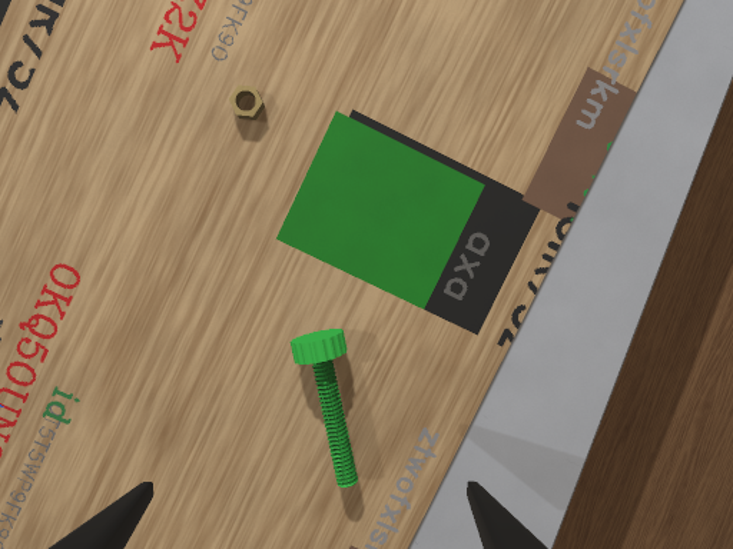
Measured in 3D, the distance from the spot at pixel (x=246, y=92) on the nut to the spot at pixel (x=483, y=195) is 4.6in.
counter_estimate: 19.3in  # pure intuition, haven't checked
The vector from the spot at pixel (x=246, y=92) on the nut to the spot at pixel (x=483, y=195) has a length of 4.6in.
